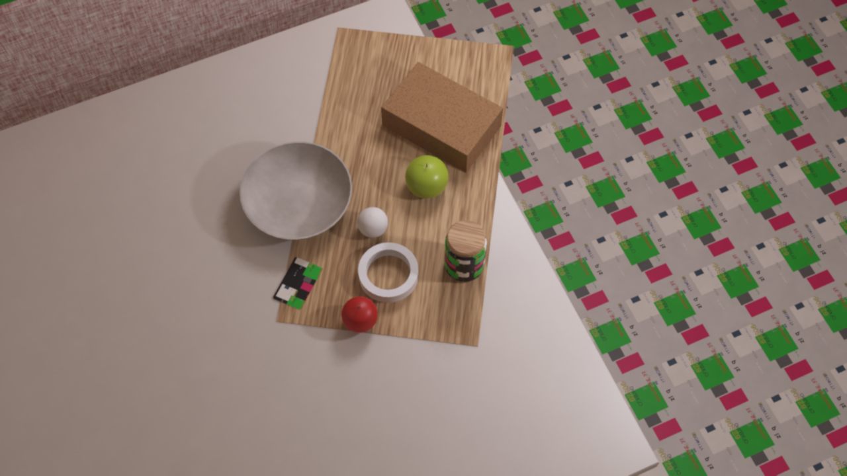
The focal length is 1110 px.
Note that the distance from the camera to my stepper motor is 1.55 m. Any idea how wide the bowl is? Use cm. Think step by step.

Distance from the camera ≈ 195.1 cm
Edge pixels: (239, 190), (351, 190)
Apparent span = 351 − 239 = 112 px
Real span = distance from the camera × apparent span ÷ focal length = 195.1 × 112 ÷ 1110 = 19.7 cm
